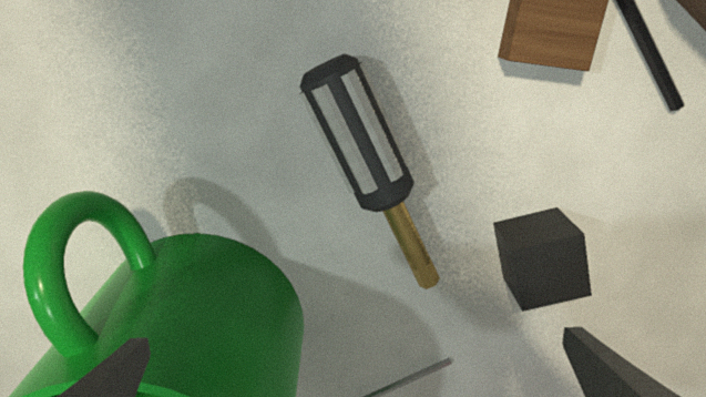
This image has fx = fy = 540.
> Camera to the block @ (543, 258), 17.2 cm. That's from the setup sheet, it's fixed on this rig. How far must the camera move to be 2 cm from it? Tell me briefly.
Going by the figure you gave, it's 15.2 cm.
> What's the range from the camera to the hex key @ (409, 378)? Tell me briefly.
The camera is separated from the hex key @ (409, 378) by 21.3 cm.
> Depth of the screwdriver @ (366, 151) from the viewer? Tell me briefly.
The distance between the lens and the screwdriver @ (366, 151) is 16.2 cm.
